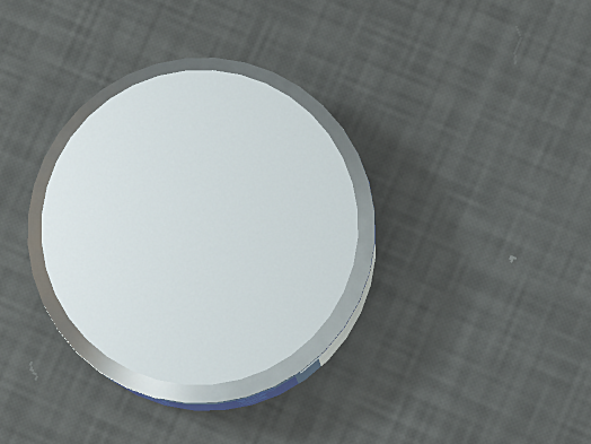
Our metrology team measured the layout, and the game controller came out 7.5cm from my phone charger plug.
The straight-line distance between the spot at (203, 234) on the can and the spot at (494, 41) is 9.7cm.
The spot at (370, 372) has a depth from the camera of 59.4cm.
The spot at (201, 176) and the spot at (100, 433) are 7.5cm apart.
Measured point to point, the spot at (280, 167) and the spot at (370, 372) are 6.2cm apart.
